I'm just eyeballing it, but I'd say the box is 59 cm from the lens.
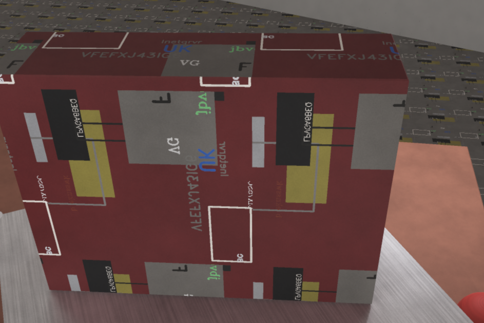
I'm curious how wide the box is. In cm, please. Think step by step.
Distance ~ 34.8 cm
Opposite edges: (10, 159), (393, 169)
Size in pixels = sqrt((393 - 10)**2 + (169 - 159)**2) = 383 px
Focal length ~ 580 px
Real size = distance * size in pixels / focal length = 34.8 * 383 / 580 = 23.0 cm
